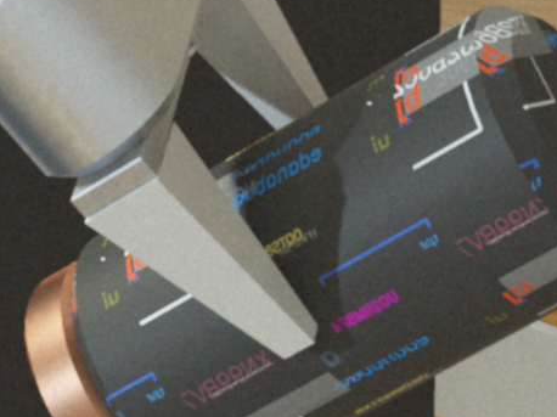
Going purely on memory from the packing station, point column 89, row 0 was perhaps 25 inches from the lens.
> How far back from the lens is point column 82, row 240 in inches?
Around 44.9 inches
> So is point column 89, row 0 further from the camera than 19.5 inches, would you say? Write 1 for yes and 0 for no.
1
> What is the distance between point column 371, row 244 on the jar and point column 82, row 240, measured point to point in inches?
Around 16.2 inches
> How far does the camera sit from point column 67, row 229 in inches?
Around 44.4 inches
